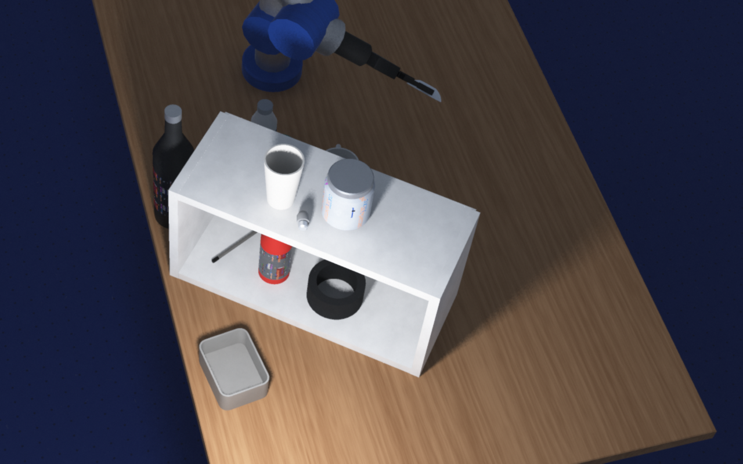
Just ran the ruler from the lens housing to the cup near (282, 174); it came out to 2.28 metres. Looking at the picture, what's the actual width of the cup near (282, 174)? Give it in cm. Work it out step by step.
Distance from the camera ~ 228.0 cm, as given
Endpoints: (265, 176), (300, 176)
Size in the image = 300 - 265 = 35 px
Focal length ~ 1370 px
Physical size = distance from the camera * size in the image / focal length = 228.0 * 35 / 1370 = 5.8 cm
